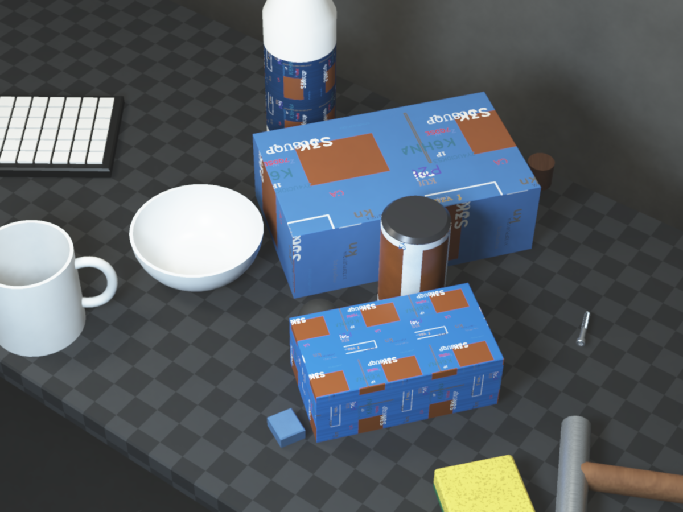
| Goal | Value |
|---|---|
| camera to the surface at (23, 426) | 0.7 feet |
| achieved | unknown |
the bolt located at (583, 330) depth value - 4.4 feet.
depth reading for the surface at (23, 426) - 6.8 feet.
